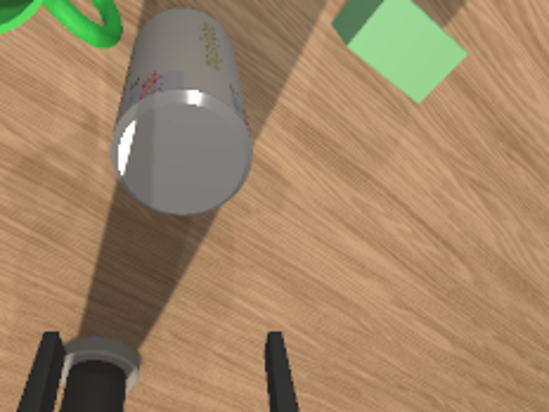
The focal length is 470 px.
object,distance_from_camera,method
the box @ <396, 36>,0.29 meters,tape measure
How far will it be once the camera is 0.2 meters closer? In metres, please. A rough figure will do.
0.09 meters
